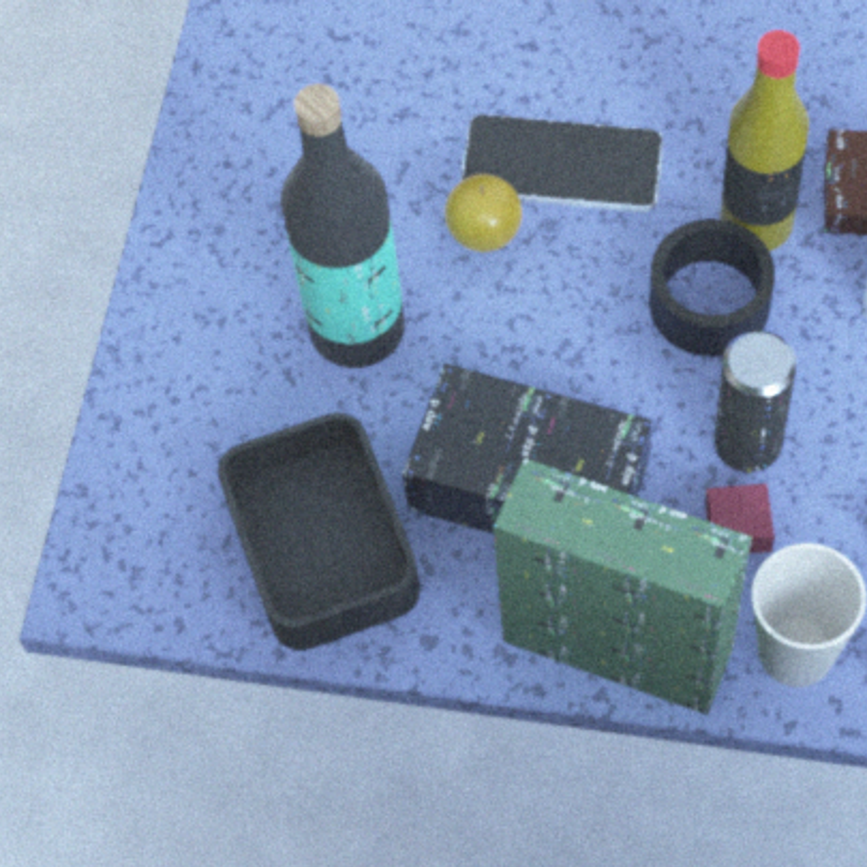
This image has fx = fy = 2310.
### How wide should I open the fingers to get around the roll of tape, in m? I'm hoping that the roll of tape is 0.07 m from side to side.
approx. 0.1 m

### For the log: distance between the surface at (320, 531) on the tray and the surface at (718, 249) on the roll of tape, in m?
approx. 0.39 m

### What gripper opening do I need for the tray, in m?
approx. 0.12 m

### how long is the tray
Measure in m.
approx. 0.16 m

